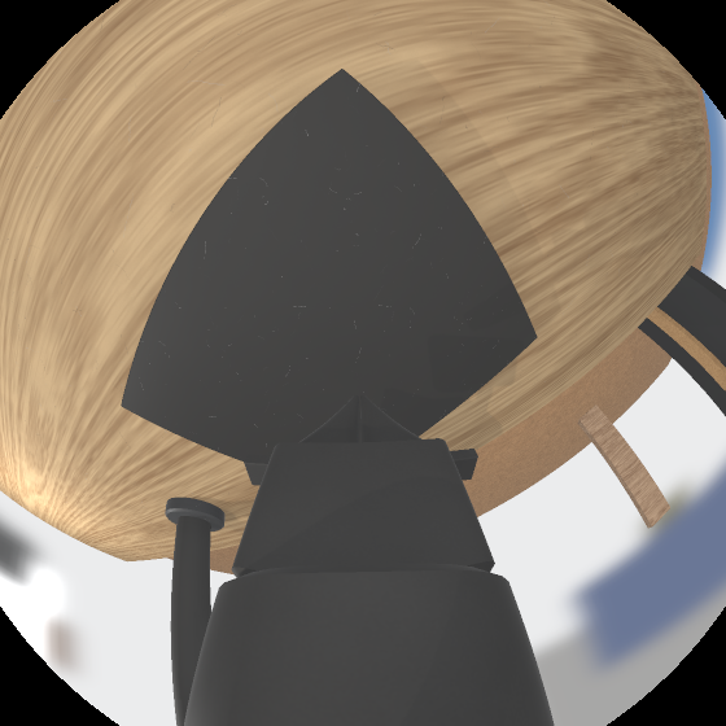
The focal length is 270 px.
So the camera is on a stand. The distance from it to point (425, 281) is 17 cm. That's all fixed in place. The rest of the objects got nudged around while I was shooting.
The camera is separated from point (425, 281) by 17 cm.
